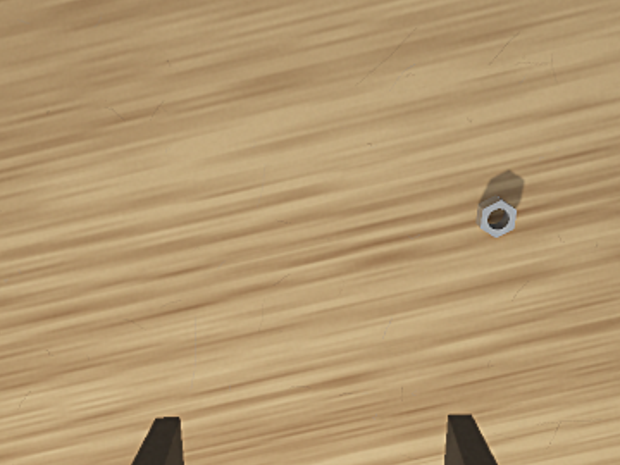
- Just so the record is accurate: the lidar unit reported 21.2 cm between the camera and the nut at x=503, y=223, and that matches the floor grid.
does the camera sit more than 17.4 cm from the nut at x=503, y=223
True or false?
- True.
